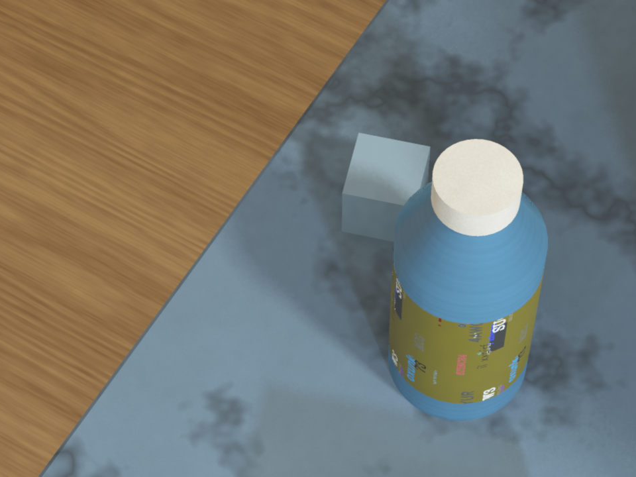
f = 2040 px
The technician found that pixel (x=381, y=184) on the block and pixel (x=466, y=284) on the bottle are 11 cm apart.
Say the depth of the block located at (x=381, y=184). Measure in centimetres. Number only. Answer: 78.1
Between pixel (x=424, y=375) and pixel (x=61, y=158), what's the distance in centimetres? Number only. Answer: 96.7
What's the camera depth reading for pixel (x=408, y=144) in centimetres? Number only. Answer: 79.1
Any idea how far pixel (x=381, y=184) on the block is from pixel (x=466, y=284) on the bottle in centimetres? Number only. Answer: 11
